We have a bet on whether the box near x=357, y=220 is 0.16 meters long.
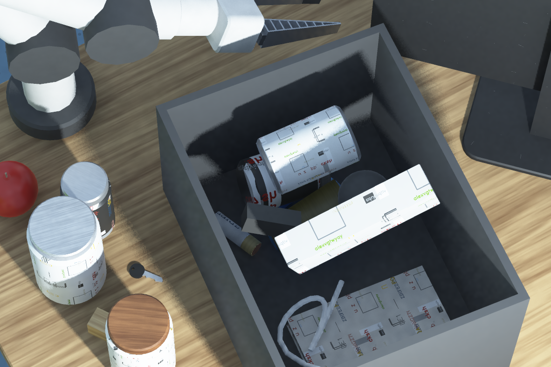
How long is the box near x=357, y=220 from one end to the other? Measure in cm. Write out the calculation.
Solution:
Depth ≈ 228.9 cm
Endpoints: (283, 257), (429, 183)
Size in pixels = sqrt((429 - 283)^2 + (257 - 183)^2) = 164 px
Focal length ≈ 1990 px
Actual size = depth * size in pixels / focal length = 228.9 * 164 / 1990 = 18.9 cm
